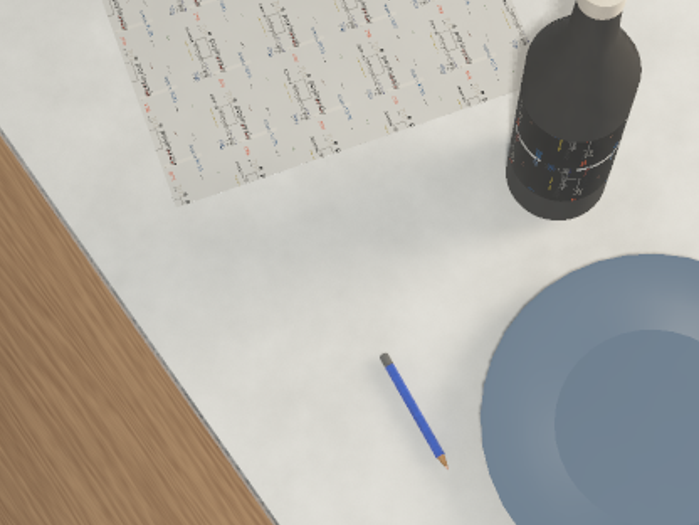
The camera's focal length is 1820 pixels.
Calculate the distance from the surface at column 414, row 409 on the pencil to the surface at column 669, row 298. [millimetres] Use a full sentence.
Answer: The Euclidean distance from the surface at column 414, row 409 on the pencil to the surface at column 669, row 298 measures 203 mm.
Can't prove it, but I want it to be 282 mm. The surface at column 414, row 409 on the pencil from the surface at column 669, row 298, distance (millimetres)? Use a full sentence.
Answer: The direct distance between the surface at column 414, row 409 on the pencil and the surface at column 669, row 298 works out to 203 mm.
